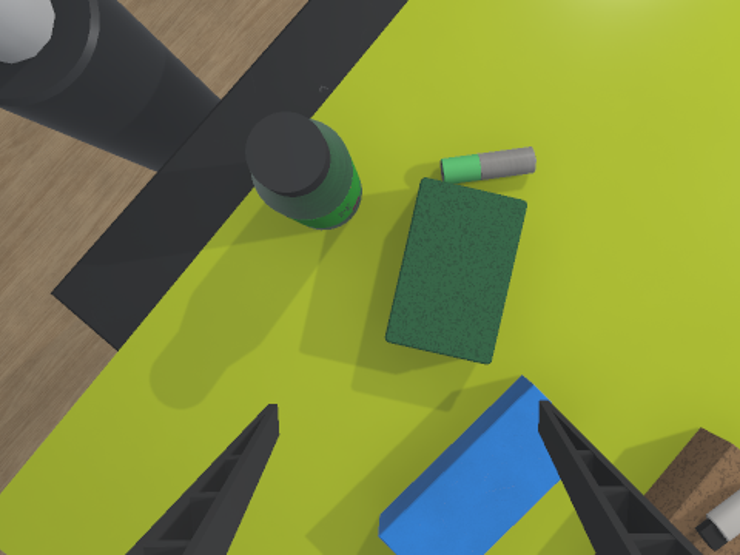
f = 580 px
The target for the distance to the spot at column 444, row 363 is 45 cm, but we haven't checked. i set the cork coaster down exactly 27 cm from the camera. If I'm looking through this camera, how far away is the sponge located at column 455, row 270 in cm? 28.7 cm.
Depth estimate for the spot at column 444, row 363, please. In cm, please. 31.9 cm.
